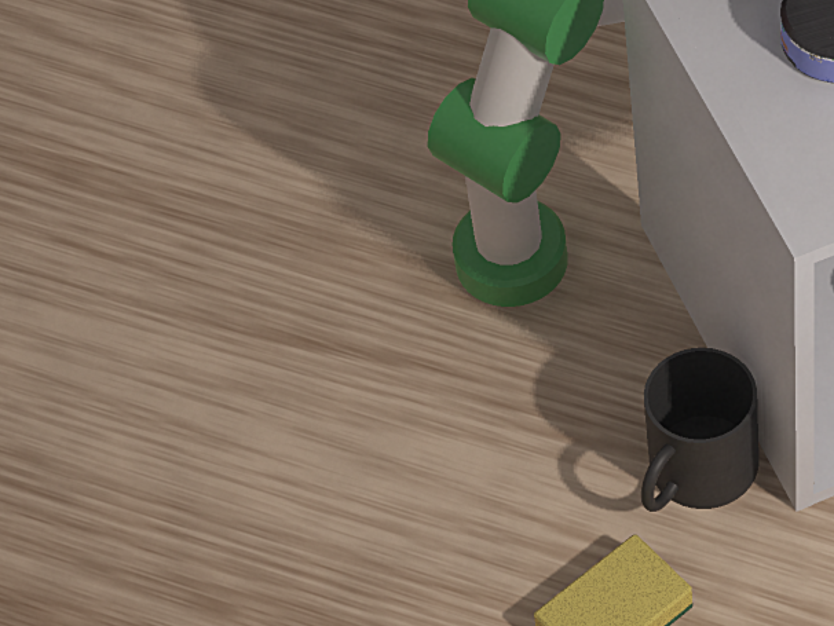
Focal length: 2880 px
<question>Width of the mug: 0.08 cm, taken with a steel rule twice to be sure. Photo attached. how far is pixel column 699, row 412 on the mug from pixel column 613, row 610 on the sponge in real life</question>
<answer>Approximately 0.19m.</answer>
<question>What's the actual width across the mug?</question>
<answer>That 0.08 cm doesn't fit this picture. I'd estimate 0.08m.</answer>
